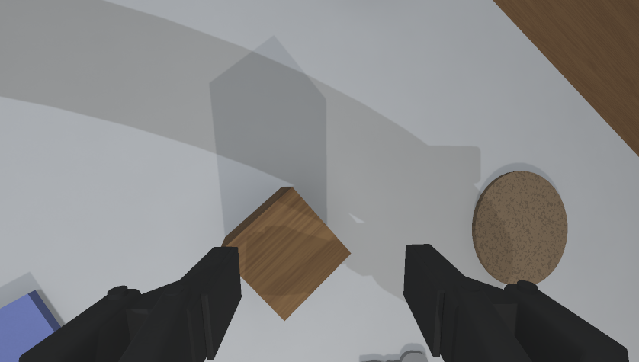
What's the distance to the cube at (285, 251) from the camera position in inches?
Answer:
6.2 in
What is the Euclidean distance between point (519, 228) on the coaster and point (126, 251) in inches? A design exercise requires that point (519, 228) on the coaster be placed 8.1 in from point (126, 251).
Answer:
11.9 in
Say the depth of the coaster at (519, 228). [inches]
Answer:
10 in
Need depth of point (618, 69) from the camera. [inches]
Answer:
52.6 in
